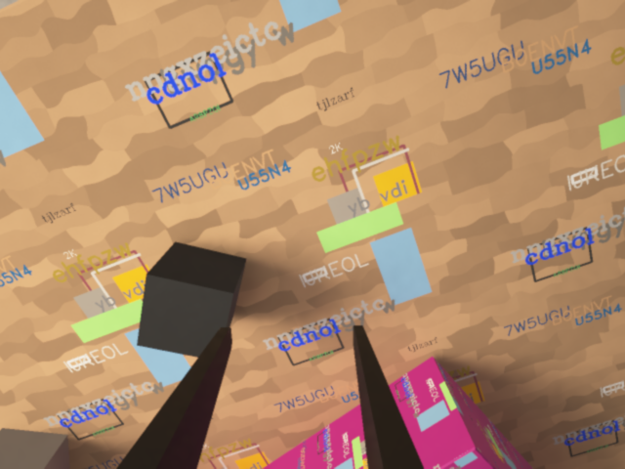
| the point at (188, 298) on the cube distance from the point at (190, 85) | 4.4 inches |
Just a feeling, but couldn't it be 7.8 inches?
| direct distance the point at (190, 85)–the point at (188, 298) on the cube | 4.4 inches |
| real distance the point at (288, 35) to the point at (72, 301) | 8.1 inches |
